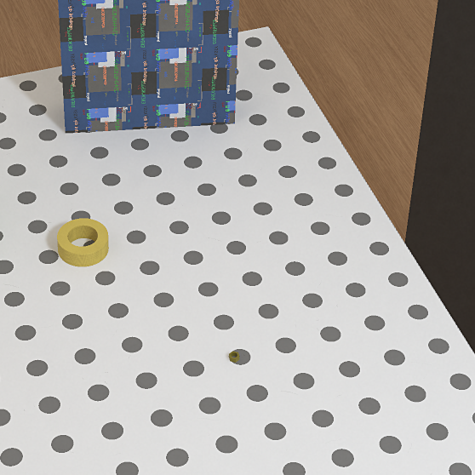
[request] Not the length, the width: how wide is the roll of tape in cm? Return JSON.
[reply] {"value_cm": 5}
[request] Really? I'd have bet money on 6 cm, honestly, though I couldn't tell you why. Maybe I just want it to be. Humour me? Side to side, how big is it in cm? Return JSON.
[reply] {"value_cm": 5}
